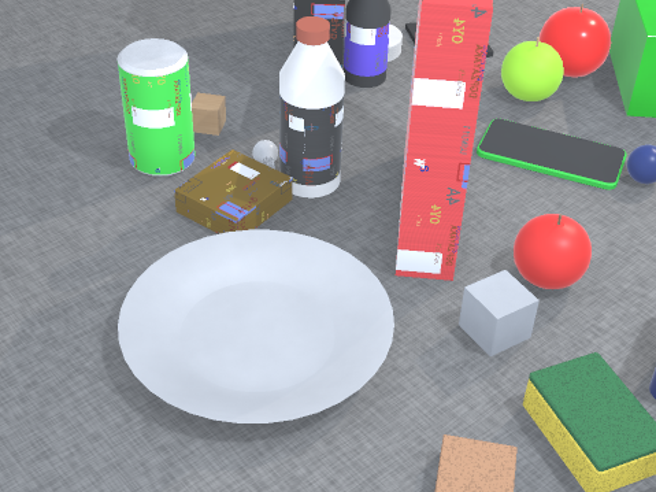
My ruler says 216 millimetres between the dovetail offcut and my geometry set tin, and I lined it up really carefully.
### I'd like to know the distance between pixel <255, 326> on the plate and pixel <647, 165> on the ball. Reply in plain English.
roughly 435 millimetres

